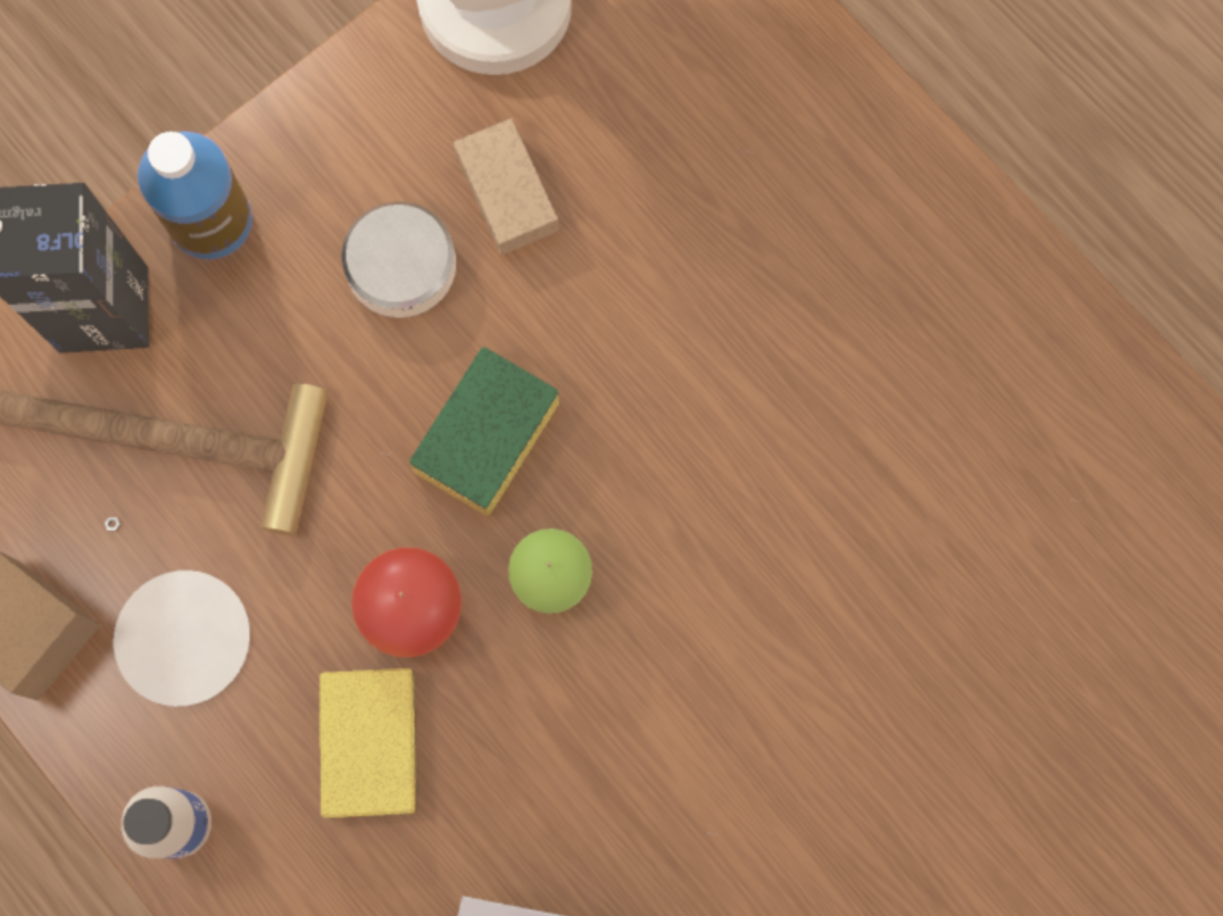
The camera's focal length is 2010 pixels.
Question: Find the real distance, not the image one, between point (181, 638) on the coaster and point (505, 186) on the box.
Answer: 0.41 meters

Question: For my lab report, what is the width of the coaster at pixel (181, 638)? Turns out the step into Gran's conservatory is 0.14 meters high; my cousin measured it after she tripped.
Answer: 0.1 meters

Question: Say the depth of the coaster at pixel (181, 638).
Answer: 1.47 meters

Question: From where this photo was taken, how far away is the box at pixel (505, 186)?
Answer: 1.55 meters

